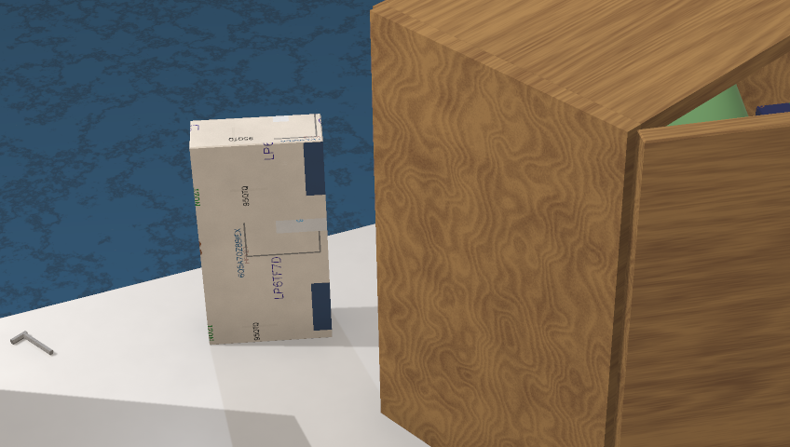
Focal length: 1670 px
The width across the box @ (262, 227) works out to 0.09 m.
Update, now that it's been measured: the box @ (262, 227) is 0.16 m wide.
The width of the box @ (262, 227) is 0.16 m.
